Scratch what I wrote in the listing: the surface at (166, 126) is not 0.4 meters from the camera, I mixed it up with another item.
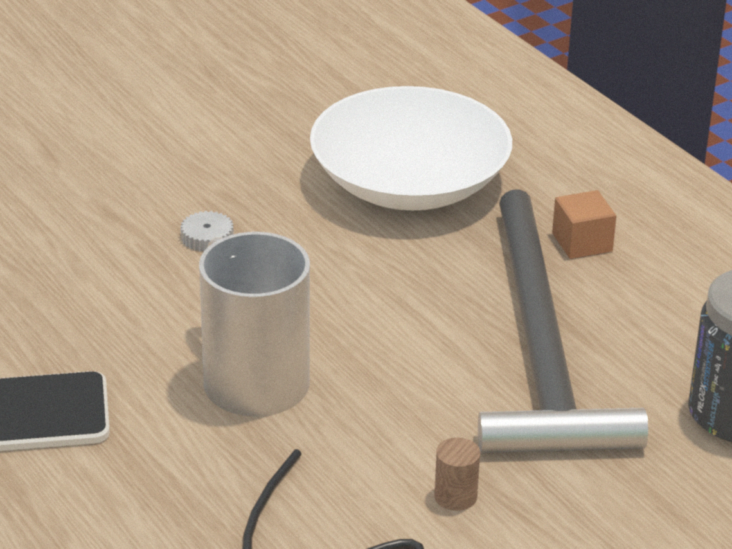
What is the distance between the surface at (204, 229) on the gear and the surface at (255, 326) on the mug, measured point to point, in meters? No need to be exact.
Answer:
I get 0.2 meters.
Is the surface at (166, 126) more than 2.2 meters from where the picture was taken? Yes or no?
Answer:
No
